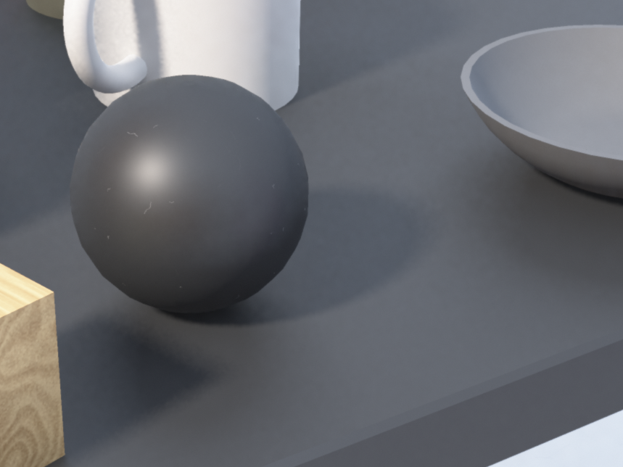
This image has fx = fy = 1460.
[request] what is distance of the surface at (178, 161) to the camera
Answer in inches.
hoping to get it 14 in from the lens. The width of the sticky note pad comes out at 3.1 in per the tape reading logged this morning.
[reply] The scene depth at the surface at (178, 161) is 14.9 in.
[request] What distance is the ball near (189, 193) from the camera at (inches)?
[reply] In camera coordinates, the ball near (189, 193) has a depth of 14.8 in.
